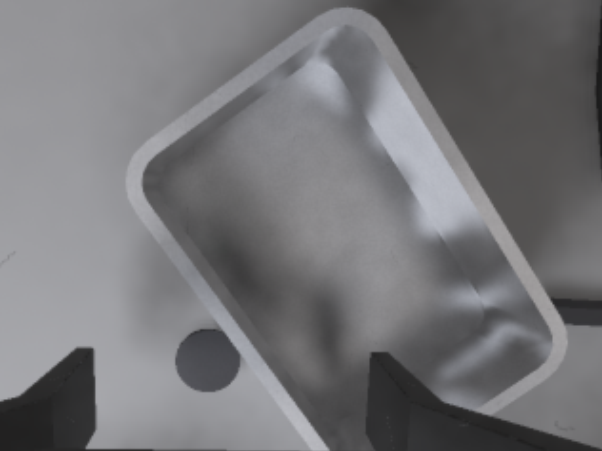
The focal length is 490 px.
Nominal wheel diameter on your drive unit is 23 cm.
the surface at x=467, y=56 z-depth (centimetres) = 15
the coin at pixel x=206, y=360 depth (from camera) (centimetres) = 14
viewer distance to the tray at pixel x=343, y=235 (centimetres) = 14
